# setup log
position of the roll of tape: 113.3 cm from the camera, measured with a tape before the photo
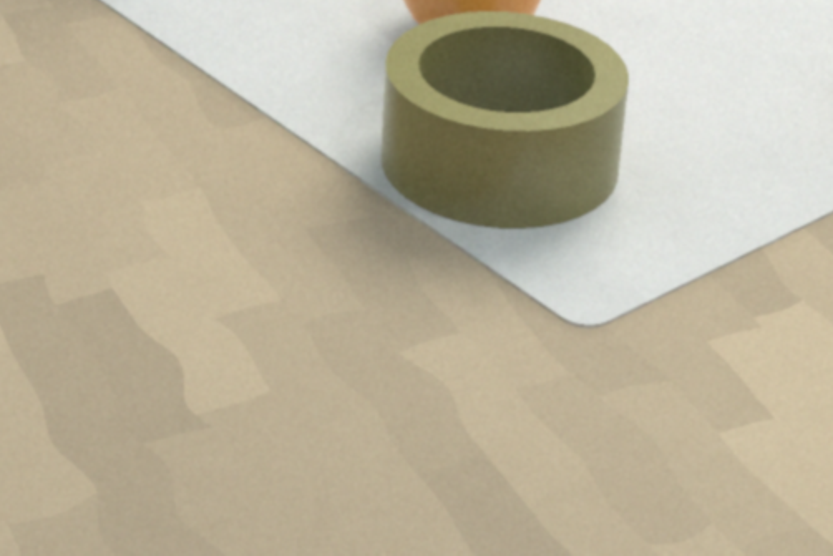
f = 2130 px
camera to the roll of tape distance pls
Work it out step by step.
Depth ≈ 113.3 cm (from the question)
There's nothing to calculate: the depth is 113.3 cm.
